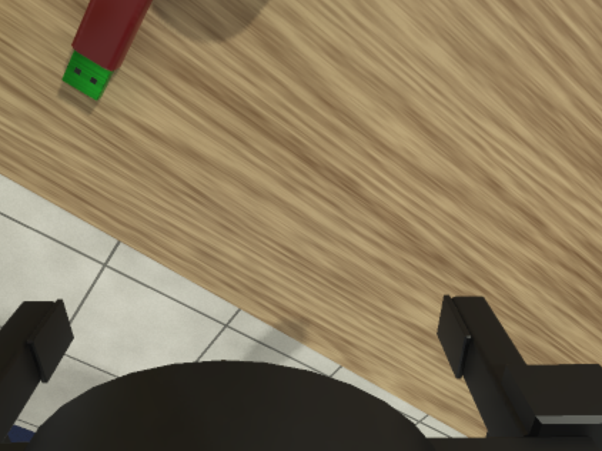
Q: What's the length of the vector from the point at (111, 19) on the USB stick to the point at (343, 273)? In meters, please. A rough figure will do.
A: approximately 0.12 metres
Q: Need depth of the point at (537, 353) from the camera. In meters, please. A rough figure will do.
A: approximately 0.21 metres
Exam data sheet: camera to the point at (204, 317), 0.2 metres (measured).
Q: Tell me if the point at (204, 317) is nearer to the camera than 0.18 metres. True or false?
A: false
